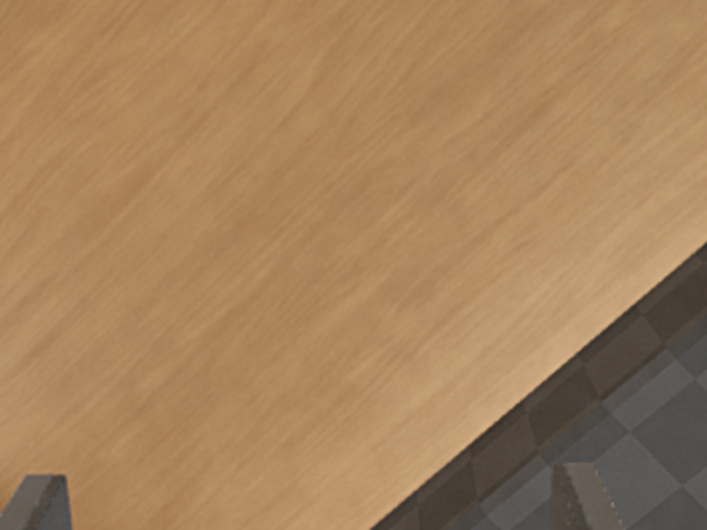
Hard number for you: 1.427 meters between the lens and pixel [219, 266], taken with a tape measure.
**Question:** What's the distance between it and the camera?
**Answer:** 1.427 meters

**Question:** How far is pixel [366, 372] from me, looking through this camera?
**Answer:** 1.467 meters

